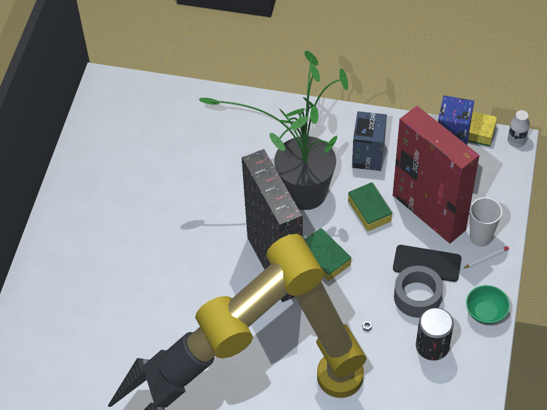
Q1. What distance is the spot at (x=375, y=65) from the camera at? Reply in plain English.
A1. Close to 14.4 feet.

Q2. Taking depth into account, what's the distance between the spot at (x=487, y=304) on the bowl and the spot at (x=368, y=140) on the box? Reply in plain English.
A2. About 1.5 feet.

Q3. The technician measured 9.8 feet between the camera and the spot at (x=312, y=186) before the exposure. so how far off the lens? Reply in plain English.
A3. The depth is 9.8 feet.

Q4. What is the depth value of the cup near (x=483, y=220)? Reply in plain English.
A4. The camera is 9.9 feet from the cup near (x=483, y=220).

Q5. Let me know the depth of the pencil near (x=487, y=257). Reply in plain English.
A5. That's 9.9 feet.

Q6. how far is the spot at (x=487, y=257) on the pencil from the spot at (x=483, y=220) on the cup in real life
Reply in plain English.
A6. I get 0.3 feet.

